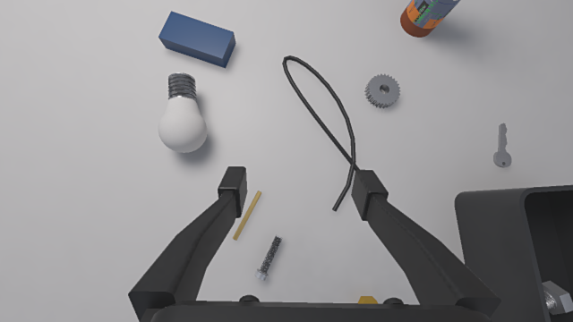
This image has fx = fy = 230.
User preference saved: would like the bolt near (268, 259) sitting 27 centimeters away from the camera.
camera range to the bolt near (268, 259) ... 22.1 centimeters
